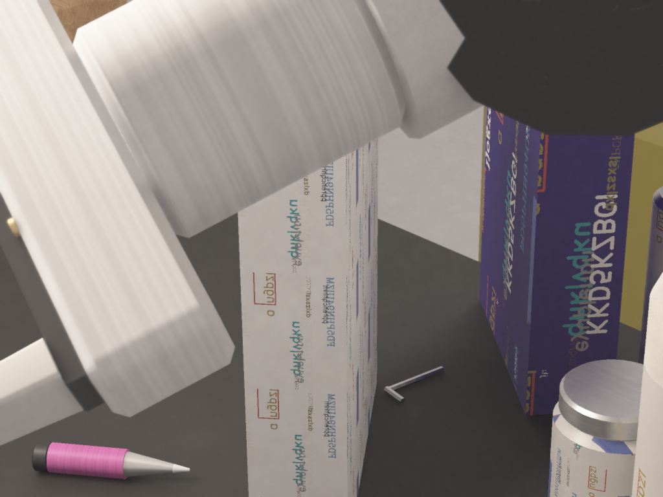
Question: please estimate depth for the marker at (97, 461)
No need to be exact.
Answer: About 102 centimetres

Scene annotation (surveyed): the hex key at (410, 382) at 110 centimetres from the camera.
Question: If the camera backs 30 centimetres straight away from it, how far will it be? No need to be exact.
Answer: 140 centimetres

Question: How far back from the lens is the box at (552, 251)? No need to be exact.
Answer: About 101 centimetres

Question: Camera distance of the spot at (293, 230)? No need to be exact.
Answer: About 85 centimetres

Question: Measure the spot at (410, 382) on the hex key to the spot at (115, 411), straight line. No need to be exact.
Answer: About 70 centimetres

